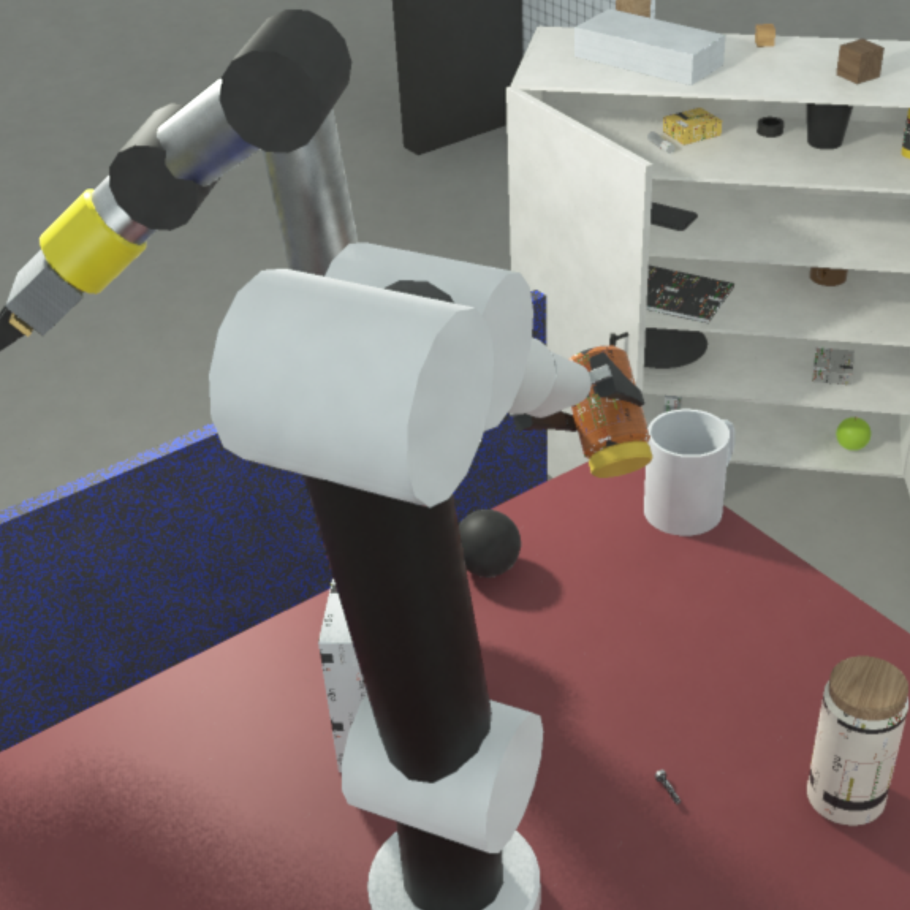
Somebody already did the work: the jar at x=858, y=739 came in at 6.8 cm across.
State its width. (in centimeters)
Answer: 6.8 centimetres
